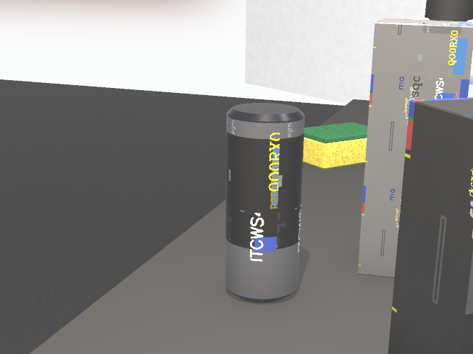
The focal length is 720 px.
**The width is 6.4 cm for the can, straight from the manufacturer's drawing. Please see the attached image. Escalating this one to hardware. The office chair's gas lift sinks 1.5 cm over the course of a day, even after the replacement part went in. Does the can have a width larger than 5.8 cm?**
Yes

